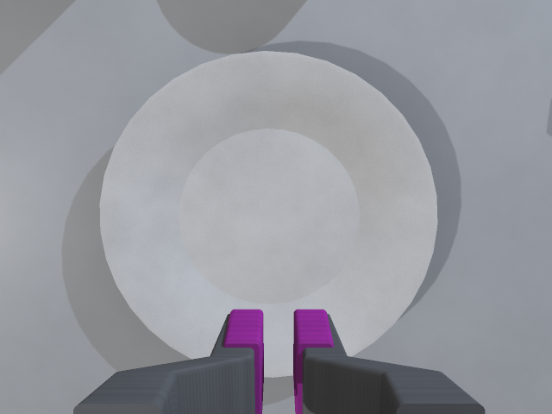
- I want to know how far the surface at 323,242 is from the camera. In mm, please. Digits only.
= 298
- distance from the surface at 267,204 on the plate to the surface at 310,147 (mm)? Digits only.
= 44
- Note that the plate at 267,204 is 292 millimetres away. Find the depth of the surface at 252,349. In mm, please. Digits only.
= 111
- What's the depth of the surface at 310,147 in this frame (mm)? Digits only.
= 284
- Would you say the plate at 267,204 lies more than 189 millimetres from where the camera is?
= yes
